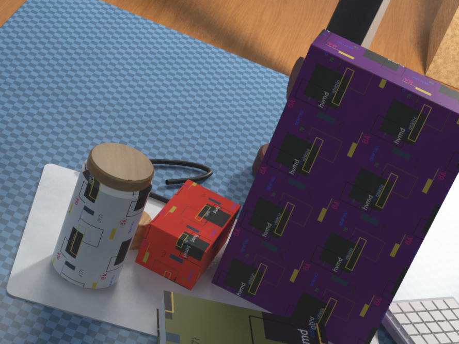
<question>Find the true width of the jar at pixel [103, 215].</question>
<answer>0.08 meters</answer>
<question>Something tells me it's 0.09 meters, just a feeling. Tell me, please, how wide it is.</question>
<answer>0.08 meters</answer>
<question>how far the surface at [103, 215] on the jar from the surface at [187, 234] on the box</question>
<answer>0.14 meters</answer>
